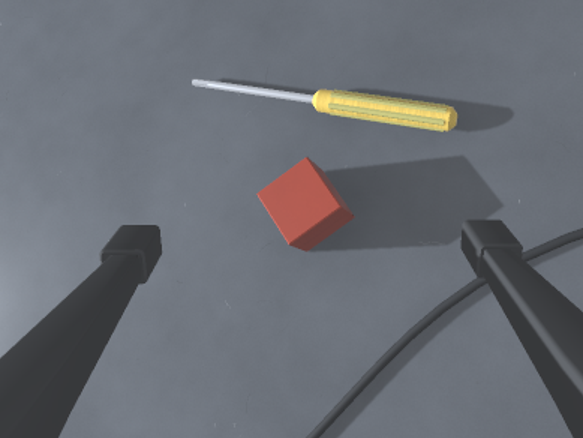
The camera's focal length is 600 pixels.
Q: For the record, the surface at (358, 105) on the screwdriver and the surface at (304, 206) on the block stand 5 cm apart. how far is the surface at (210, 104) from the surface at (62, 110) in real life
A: Approx. 8 cm
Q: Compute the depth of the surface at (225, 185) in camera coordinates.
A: Approx. 27 cm
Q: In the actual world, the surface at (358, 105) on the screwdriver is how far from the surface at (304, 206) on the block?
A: 5 cm
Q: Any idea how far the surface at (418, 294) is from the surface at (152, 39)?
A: Approx. 18 cm
